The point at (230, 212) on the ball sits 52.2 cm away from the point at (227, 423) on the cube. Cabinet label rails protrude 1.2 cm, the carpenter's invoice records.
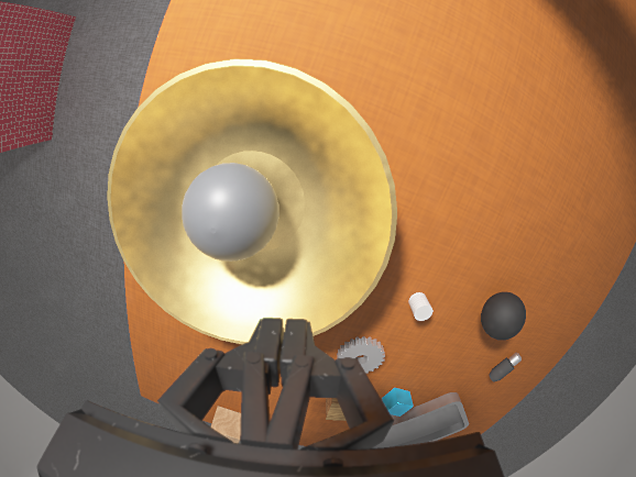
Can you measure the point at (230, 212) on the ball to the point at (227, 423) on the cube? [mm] 522 mm
